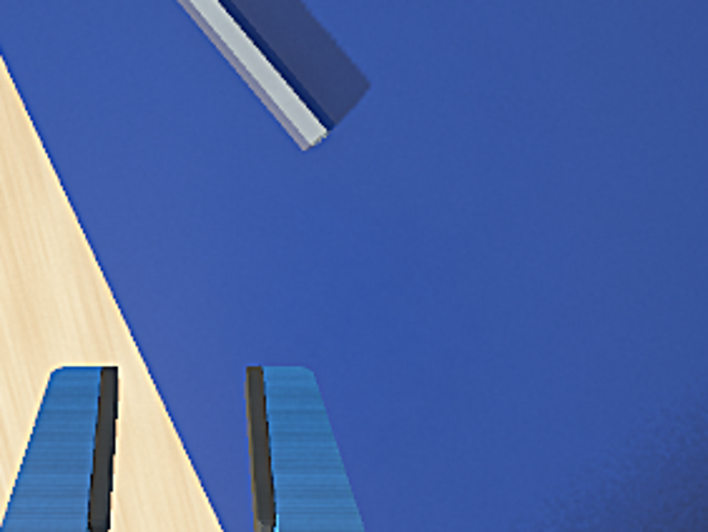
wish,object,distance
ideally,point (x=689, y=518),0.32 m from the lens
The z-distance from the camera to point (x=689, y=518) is 0.21 m.
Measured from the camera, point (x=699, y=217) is 0.2 m away.
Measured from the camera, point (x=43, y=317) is 0.21 m away.
